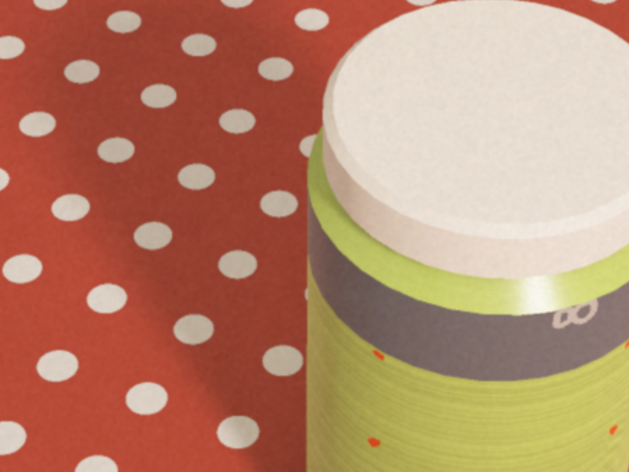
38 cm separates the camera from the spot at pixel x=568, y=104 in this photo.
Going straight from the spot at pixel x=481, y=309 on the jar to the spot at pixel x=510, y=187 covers 2.4 cm.
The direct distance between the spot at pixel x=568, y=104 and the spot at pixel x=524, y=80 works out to 1.1 cm.
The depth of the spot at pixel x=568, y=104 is 38 cm.
